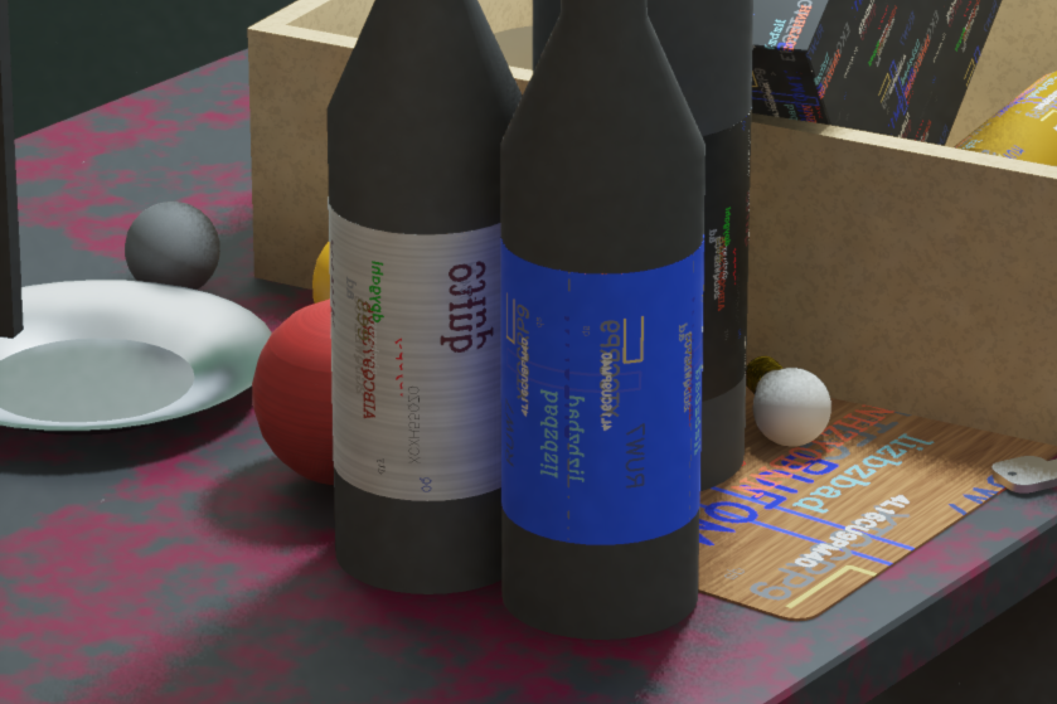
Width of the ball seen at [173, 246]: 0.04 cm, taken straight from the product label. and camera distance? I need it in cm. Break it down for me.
0.04 cm can't be right, so I'll go by the picture.
Actual size ≈ 4.2 cm
Edge pixels: (126, 237), (219, 250)
Size in the image = sqrt((219 - 126)^2 + (250 - 237)^2) = 94 px
Focal length ≈ 4330 px
Distance from the camera = focal length * actual size / size in the image = 4330 * 4.2 / 94 = 193.5 cm
